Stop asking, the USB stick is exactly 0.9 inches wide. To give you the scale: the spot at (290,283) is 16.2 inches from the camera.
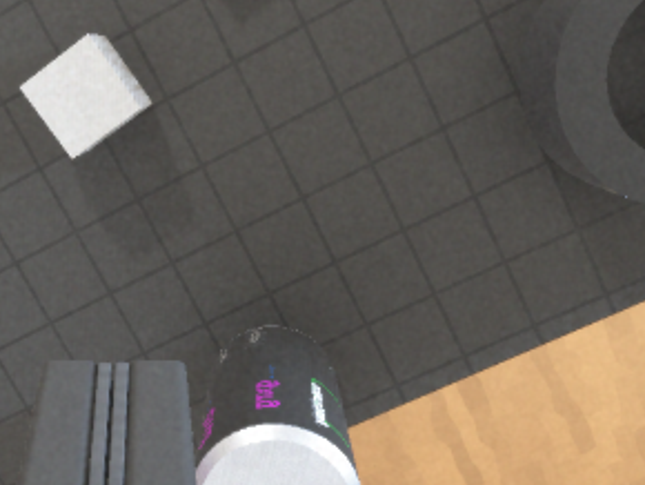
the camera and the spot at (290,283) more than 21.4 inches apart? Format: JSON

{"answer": false}

